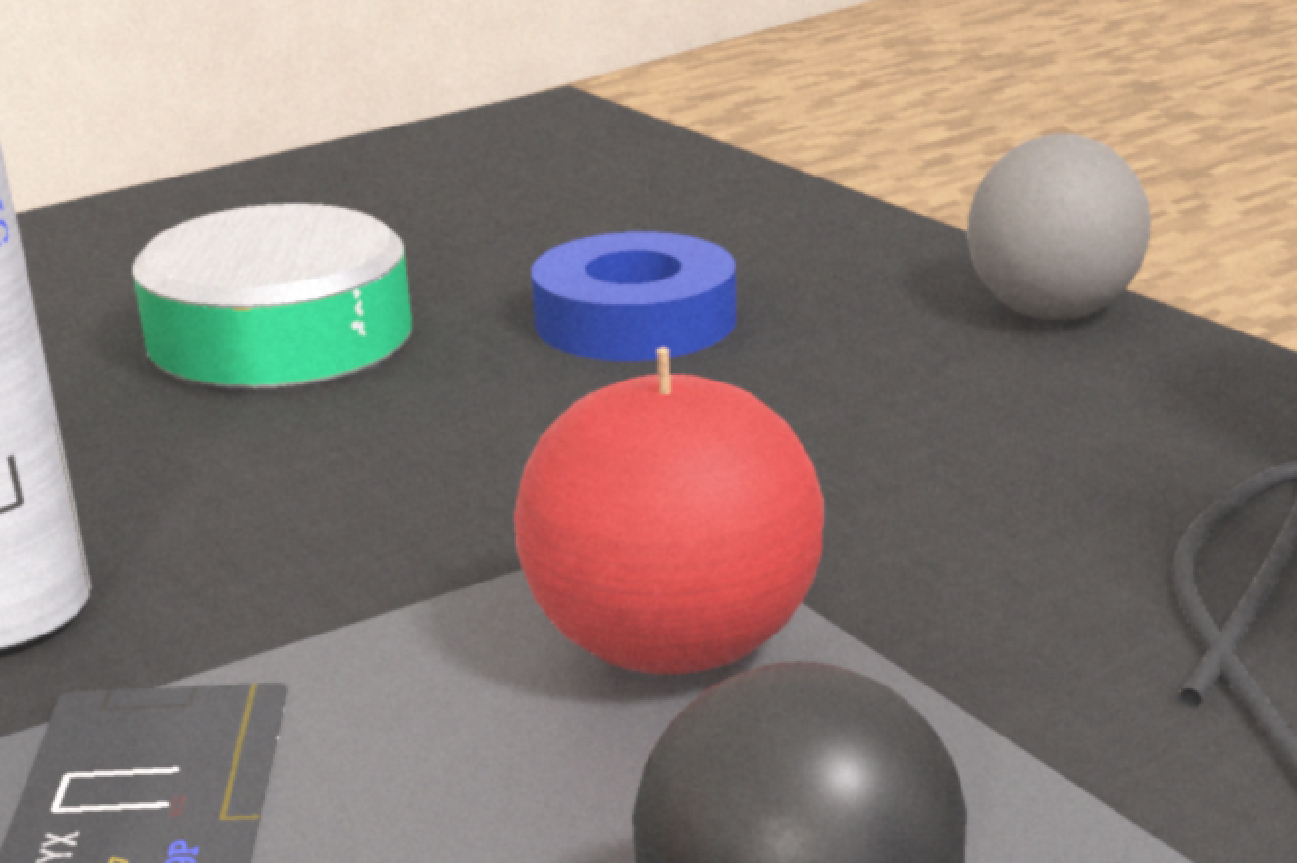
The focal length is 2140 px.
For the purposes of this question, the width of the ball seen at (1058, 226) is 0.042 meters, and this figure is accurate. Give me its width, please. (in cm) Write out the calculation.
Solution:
Actual span ≈ 4.2 cm (from the question)
There's nothing to calculate: the width is 4.2 cm.
